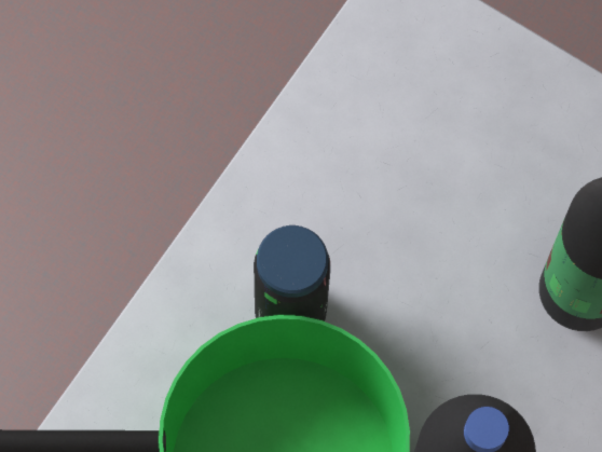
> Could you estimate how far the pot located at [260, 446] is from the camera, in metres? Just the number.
1.76
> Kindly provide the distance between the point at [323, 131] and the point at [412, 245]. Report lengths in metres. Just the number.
0.13
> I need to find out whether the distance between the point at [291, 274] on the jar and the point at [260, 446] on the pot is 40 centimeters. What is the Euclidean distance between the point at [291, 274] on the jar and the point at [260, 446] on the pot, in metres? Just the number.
0.18
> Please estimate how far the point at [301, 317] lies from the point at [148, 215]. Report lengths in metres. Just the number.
0.96
